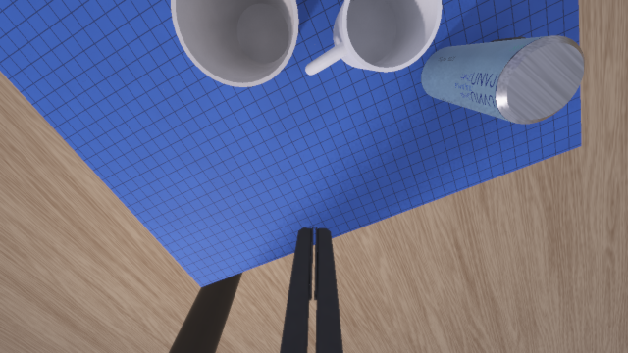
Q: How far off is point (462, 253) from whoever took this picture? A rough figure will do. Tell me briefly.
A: Roughly 135 centimetres.
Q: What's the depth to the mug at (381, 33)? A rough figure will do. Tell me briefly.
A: About 26 centimetres from the camera.
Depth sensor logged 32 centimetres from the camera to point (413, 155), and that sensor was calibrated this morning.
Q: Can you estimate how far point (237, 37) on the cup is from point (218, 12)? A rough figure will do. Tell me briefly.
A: It comes to 5 centimetres.
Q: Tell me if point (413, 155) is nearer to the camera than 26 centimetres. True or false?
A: False
